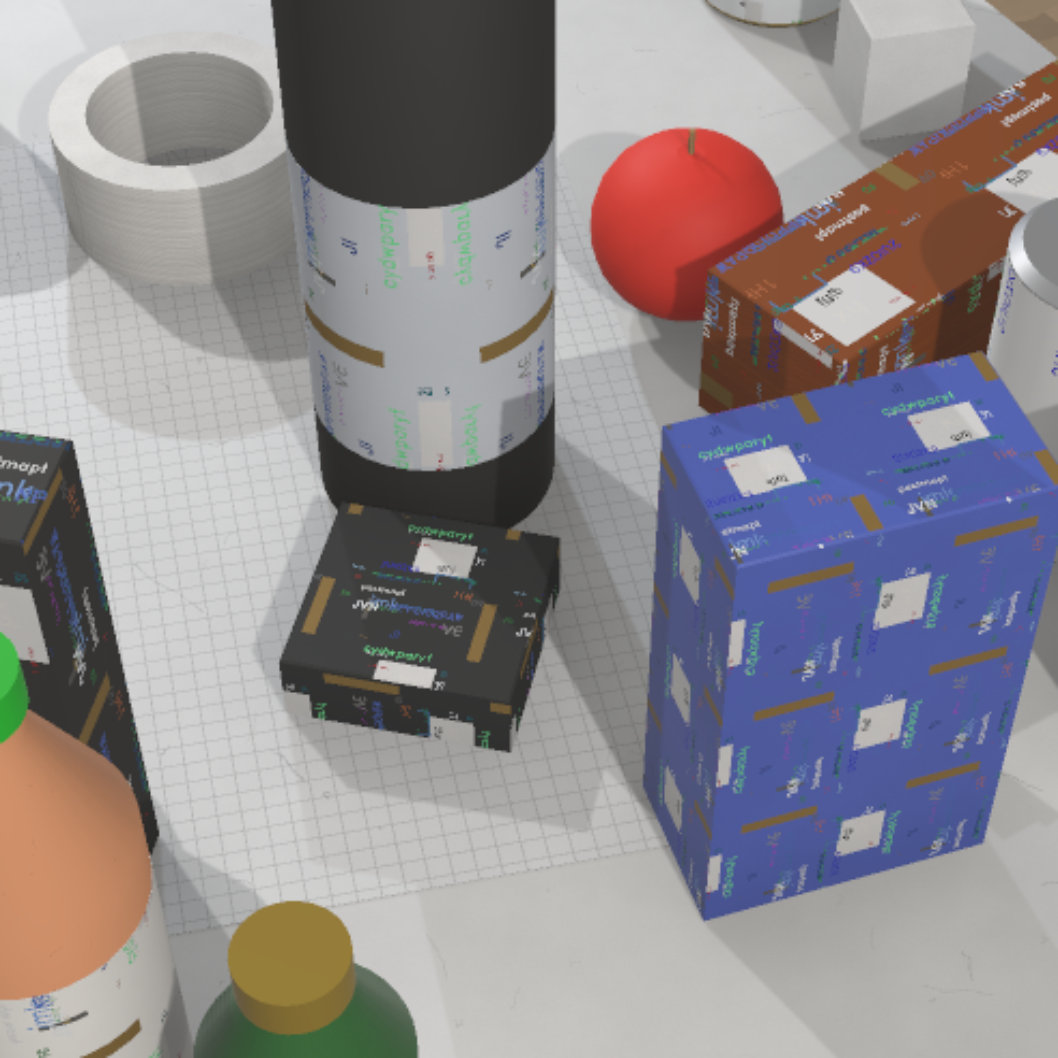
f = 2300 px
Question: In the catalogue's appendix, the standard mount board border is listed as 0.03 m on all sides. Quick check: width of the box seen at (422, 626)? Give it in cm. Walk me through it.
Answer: Depth: about 77.8 cm
Endpoints: (301, 603), (540, 646)
Size in the image = sqrt((540 - 301)^2 + (646 - 603)^2) = 243 px
Physical size = depth * size in the image / focal length = 77.8 * 243 / 2300 = 8.2 cm
